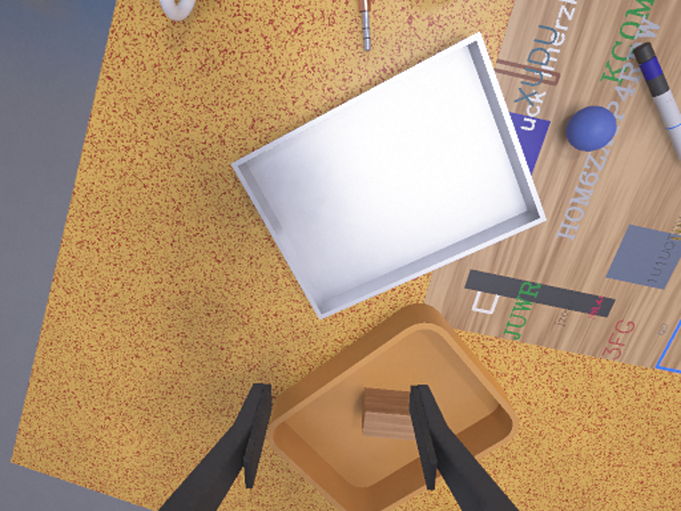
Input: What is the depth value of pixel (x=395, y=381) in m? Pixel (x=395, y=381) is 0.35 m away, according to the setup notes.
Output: In camera coordinates, pixel (x=395, y=381) has a depth of 0.35 m.
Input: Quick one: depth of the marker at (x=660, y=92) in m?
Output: The camera is separated from the marker at (x=660, y=92) by 0.267 m.
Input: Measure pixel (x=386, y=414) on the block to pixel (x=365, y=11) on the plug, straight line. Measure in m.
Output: As the crow flies, pixel (x=386, y=414) on the block to pixel (x=365, y=11) on the plug is 0.28 m.
